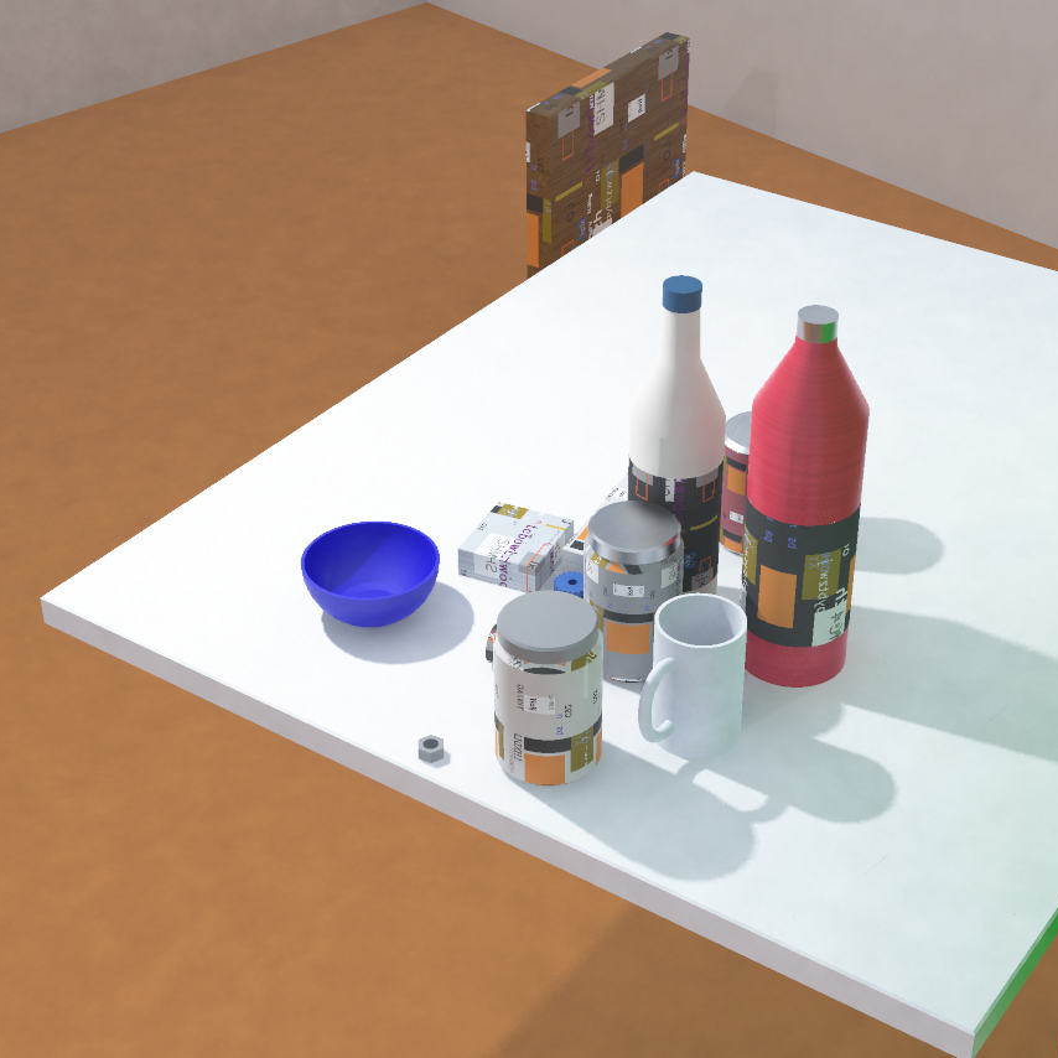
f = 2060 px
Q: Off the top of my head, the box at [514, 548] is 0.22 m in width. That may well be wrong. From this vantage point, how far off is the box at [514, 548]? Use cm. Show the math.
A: Real size: about 8.2 cm
Edge pixels: (468, 535), (561, 559)
Apparent size = sqrt((561 - 468)^2 + (559 - 535)^2) = 96 px
Distance = focal length * real size / apparent size = 2060 * 8.2 / 96 = 176.0 cm
